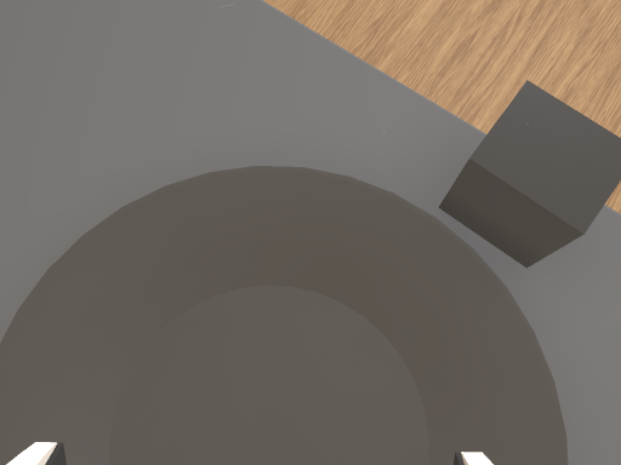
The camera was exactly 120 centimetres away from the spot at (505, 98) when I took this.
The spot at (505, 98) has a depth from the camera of 120 centimetres.
